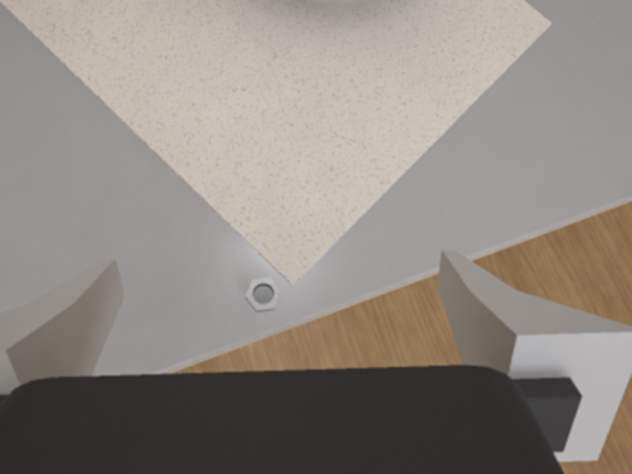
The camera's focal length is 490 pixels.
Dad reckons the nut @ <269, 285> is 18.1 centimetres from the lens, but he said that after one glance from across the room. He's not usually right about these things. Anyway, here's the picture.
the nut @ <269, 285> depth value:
25.1 centimetres.
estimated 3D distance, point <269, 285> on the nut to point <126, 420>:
17.3 centimetres.
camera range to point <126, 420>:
7.8 centimetres.
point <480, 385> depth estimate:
8.4 centimetres.
